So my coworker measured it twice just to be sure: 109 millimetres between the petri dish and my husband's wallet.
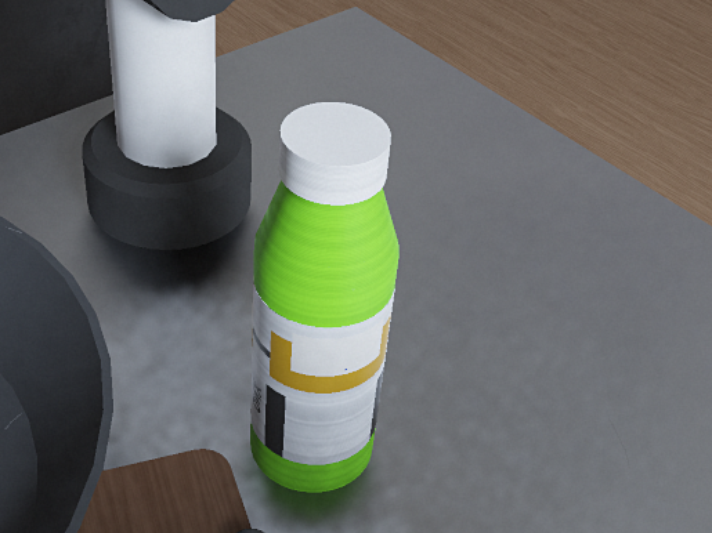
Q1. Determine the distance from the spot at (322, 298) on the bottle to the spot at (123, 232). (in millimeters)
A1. 162 millimetres

